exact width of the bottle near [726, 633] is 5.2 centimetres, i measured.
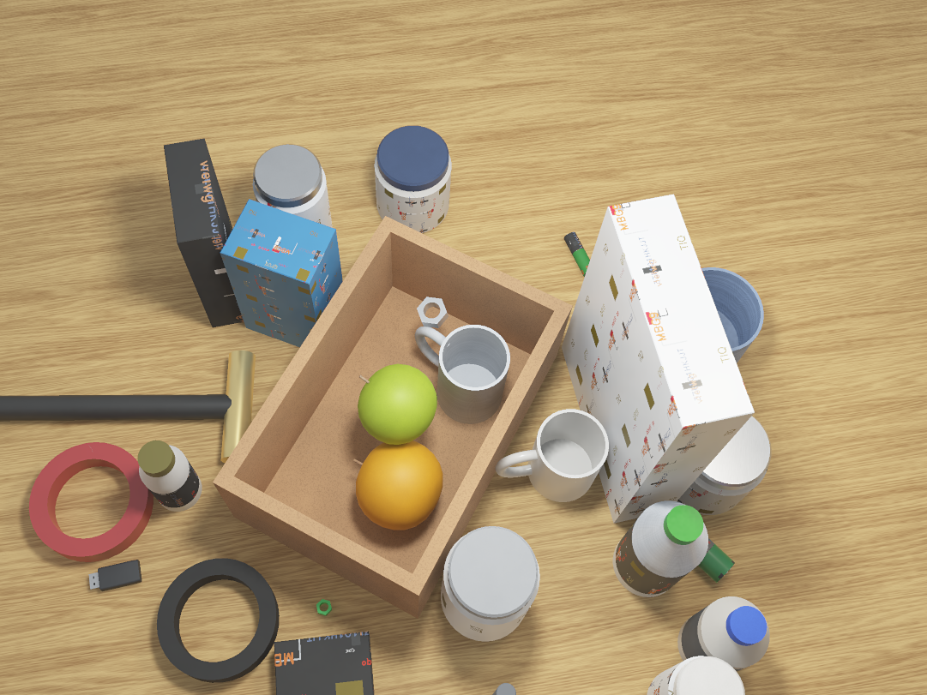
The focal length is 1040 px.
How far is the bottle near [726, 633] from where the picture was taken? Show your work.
Real size: about 5.2 cm (your figure)
Edge pixels: (720, 658), (732, 596)
Size in pixels = sqrt((732 - 720)^2 + (658 - 596)^2) = 63 px
Distance from the camera = focal length * real size / size in pixels = 1040 * 5.2 / 63 = 85.8 cm
